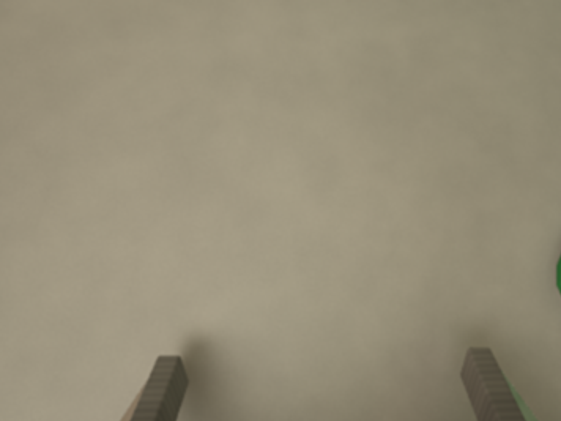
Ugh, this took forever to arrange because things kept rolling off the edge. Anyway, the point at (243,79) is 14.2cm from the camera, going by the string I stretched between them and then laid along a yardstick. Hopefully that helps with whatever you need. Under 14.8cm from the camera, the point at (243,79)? Yep
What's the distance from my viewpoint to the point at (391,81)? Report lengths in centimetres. 14cm
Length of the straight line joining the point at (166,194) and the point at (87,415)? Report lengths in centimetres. 6.6cm
